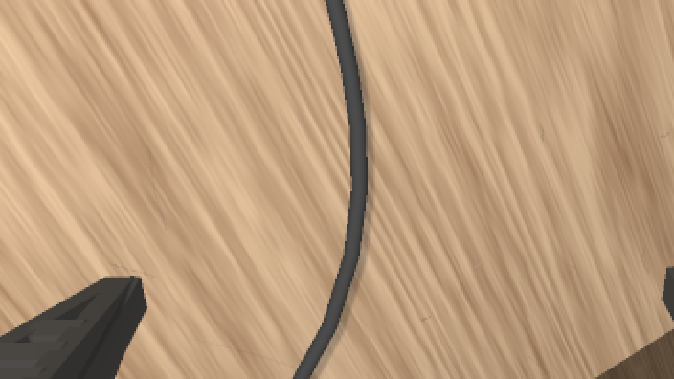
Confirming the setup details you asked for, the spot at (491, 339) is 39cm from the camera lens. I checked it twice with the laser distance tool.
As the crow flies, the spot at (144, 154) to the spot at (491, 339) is 21cm.
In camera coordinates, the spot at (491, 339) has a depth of 39cm.
